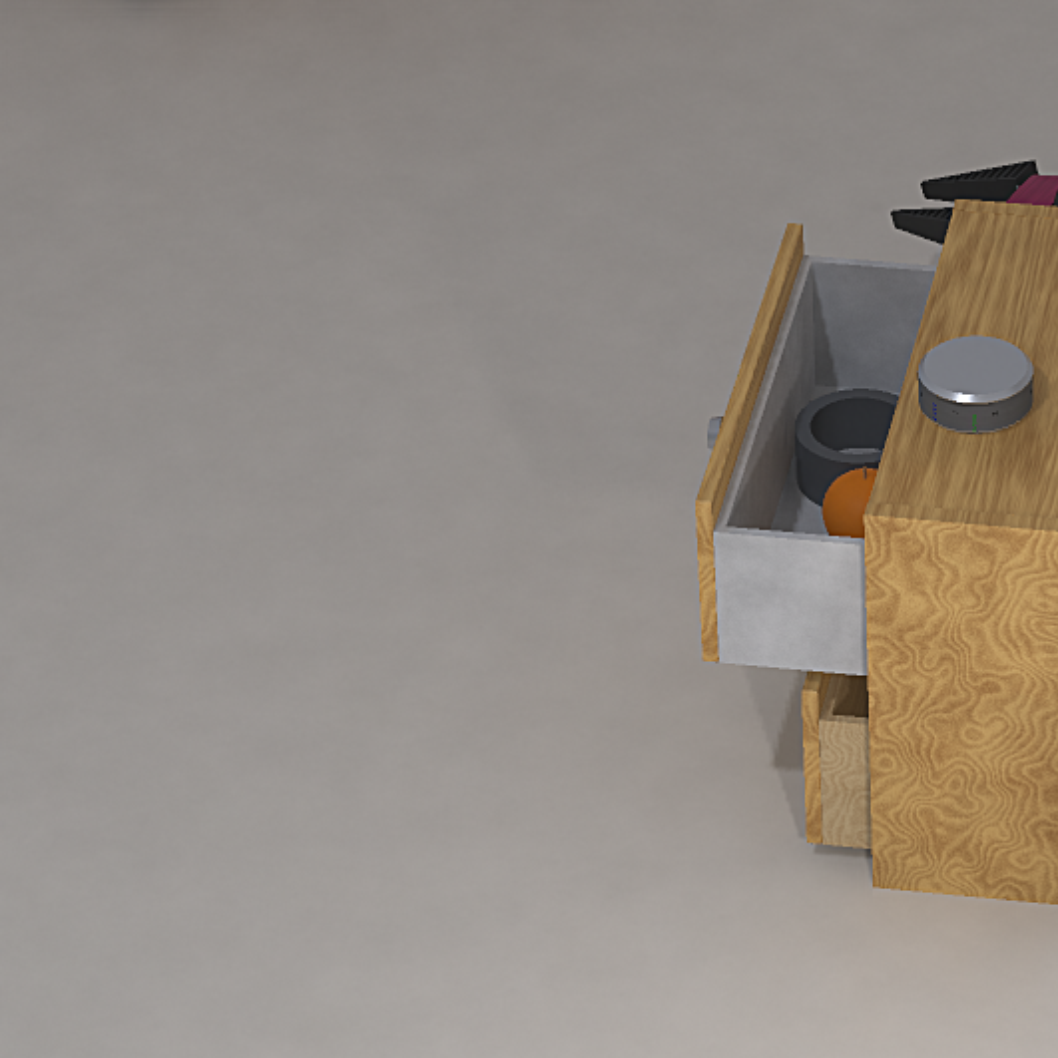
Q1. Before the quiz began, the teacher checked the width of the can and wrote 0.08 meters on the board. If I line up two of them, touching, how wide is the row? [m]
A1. 0.16

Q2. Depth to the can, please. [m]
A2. 3.93

